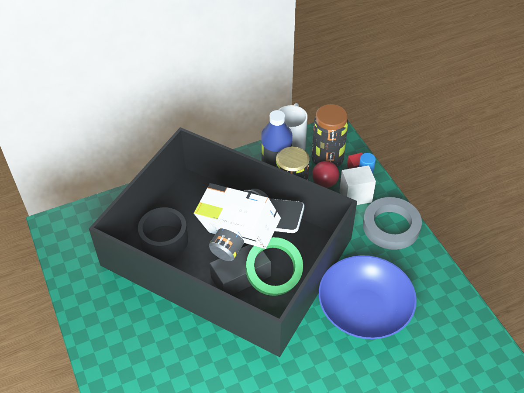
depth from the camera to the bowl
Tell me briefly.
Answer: Somewhere near 135 cm.
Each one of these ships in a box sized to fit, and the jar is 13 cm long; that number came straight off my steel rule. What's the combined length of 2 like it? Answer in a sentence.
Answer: That would be 26 cm.
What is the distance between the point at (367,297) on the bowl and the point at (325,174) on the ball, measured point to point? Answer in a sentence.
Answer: It comes to 30 cm.
